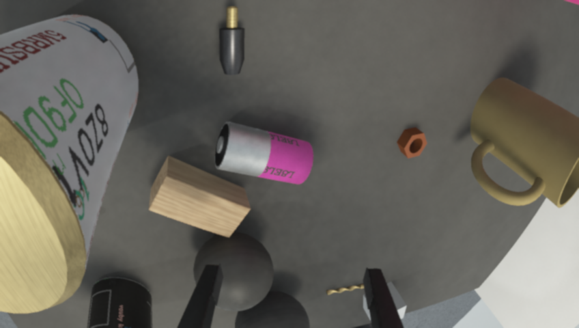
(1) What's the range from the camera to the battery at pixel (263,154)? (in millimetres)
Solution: The battery at pixel (263,154) sits 155mm from the camera.
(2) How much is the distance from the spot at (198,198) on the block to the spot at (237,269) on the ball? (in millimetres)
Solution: Between the spot at (198,198) on the block and the spot at (237,269) on the ball, the distance is 48mm.
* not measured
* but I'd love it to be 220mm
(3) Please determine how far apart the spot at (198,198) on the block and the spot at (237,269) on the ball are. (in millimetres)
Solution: The segment joining the spot at (198,198) on the block and the spot at (237,269) on the ball has a length of 48mm.
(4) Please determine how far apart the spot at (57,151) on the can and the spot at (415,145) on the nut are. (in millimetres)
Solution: The direct distance between the spot at (57,151) on the can and the spot at (415,145) on the nut works out to 219mm.
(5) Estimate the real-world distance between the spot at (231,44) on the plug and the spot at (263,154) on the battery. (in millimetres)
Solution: The Euclidean distance from the spot at (231,44) on the plug to the spot at (263,154) on the battery measures 58mm.
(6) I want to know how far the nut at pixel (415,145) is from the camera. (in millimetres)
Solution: The nut at pixel (415,145) is at a depth of 215mm.
